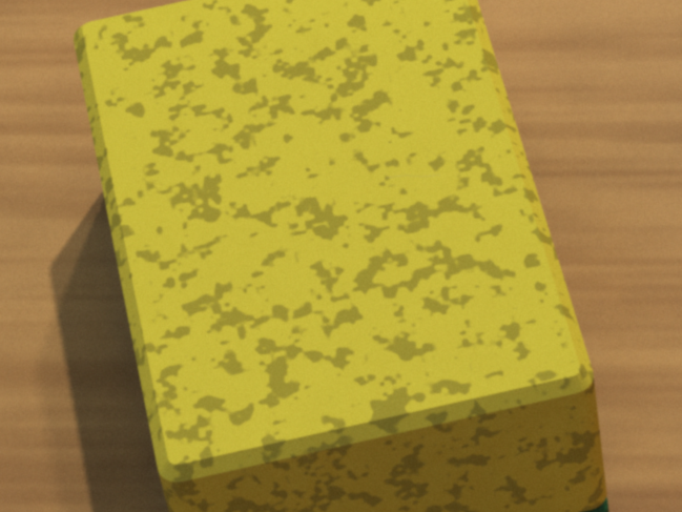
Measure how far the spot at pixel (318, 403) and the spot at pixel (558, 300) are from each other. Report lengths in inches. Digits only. 1.7
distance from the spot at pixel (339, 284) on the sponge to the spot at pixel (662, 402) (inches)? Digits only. 2.6
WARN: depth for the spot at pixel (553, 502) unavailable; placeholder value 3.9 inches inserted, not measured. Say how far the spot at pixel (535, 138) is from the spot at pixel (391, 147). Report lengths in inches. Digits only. 2.4
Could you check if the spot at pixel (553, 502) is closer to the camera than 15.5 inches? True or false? false
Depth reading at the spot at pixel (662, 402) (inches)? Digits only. 25.2
